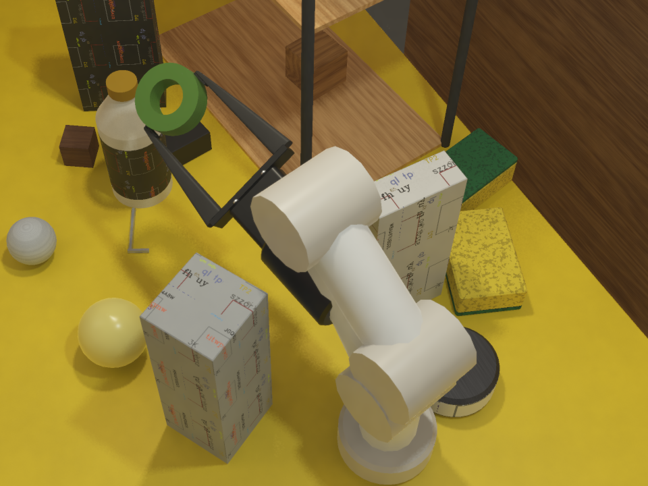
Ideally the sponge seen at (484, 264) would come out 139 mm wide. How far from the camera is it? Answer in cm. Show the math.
Physical size ≈ 7.2 cm
Edge pixels: (447, 264), (517, 257)
Size in the image = √((517 − 447)² + (264 − 257)²) = 70 px
Focal length ≈ 980 px
Distance = focal length × physical size ÷ size in the image = 980 × 7.2 ÷ 70 = 100.8 cm
